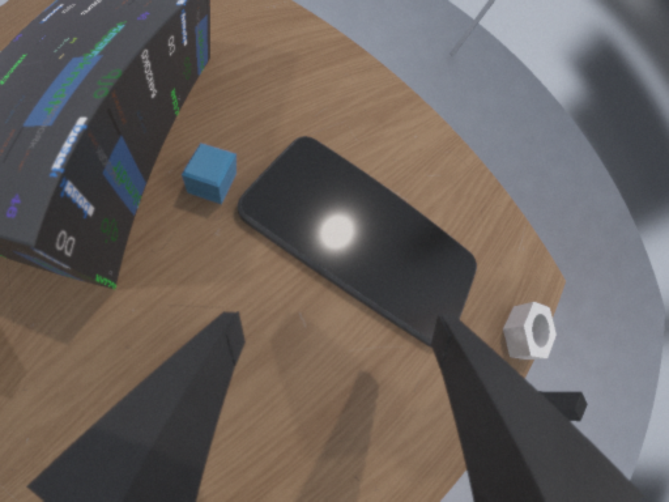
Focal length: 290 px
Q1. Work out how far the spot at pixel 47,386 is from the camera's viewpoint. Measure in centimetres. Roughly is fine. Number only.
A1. 9

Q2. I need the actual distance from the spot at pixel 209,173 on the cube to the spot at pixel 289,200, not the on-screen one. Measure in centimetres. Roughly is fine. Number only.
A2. 5

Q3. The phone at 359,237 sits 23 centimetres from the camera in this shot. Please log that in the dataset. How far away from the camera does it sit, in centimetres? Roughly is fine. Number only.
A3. 23

